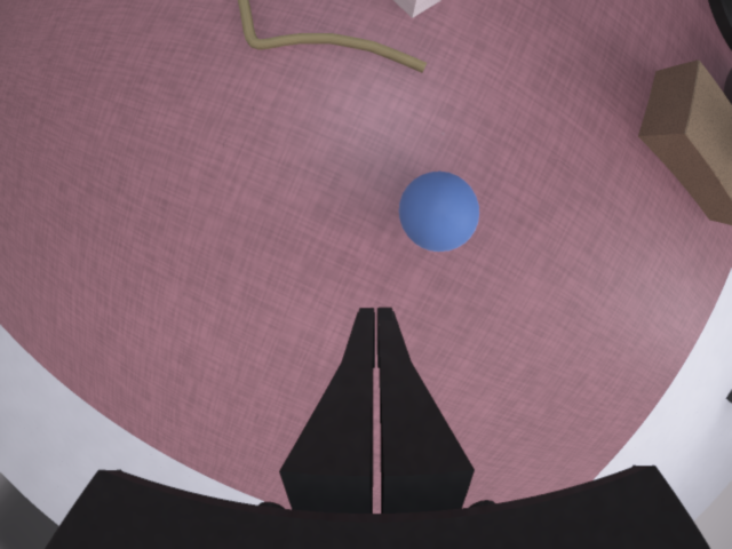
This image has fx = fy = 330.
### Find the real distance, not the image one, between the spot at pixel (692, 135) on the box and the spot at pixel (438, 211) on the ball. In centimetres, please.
Around 17 cm, point to point.

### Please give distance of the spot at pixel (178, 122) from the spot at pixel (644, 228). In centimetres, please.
They're about 31.6 cm apart.

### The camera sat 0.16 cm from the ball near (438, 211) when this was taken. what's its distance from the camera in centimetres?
0.16 cm can't be right. It looks like about 13.9 cm.

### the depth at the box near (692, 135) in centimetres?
Depth: 11.3 cm.

